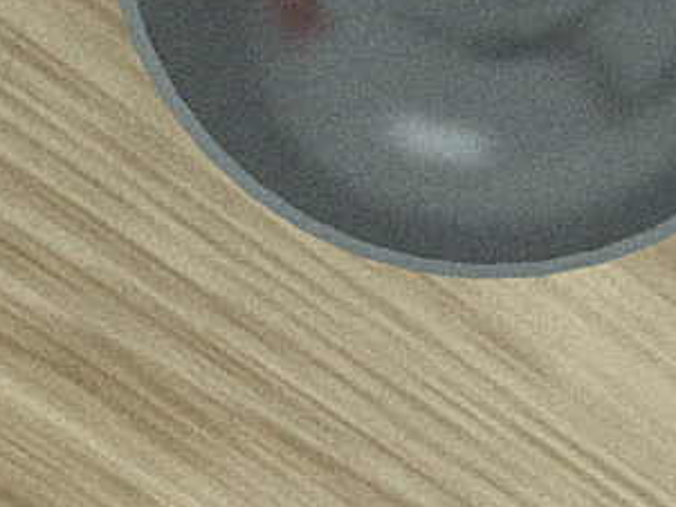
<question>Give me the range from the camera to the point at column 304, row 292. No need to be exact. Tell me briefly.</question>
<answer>It's about 37cm away.</answer>
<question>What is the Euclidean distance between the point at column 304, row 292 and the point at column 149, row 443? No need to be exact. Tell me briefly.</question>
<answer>The distance is about 5cm.</answer>
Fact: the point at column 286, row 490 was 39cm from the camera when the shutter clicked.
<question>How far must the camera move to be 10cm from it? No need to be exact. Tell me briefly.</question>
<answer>That would be 29cm.</answer>
